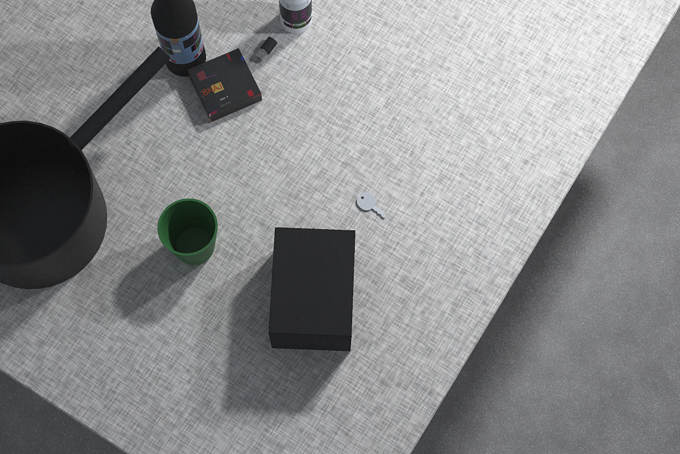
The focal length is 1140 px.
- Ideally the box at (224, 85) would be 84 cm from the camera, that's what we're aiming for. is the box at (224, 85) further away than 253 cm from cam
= No
